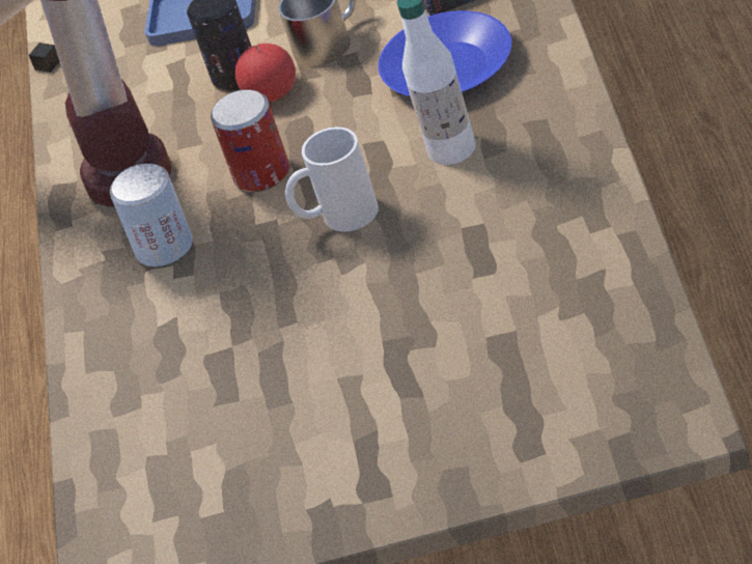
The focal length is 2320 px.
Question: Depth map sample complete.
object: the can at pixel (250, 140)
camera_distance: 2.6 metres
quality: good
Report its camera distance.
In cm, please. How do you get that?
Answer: Distance from the camera: about 260.0 cm (your figure)
There's nothing to calculate: the depth is 260.0 cm.
